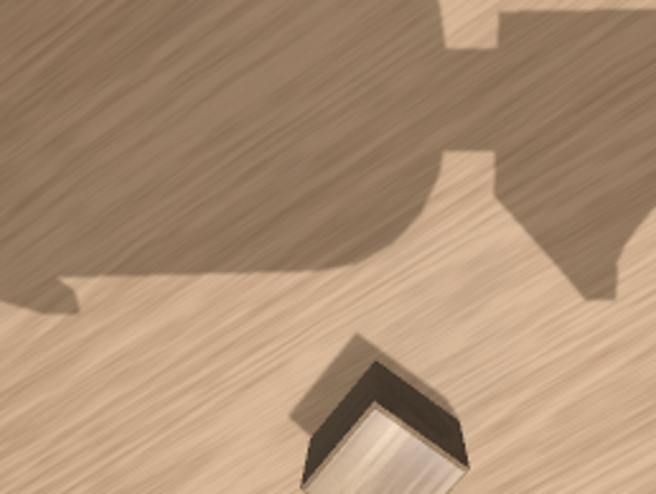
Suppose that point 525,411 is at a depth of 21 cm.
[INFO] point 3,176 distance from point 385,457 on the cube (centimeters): 11.7
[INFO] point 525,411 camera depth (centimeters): 21
